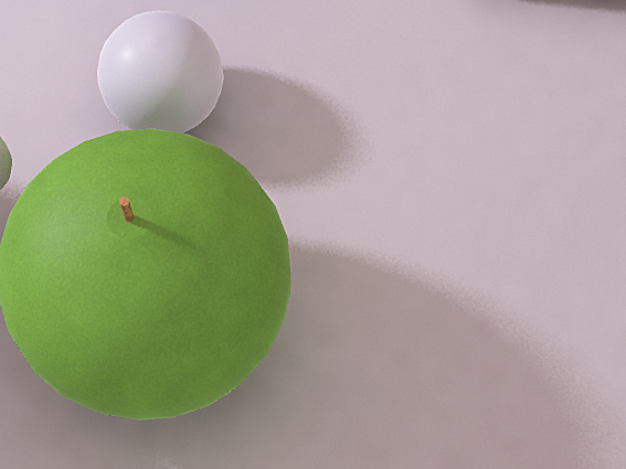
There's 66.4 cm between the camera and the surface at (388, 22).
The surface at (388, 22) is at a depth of 66.4 cm.
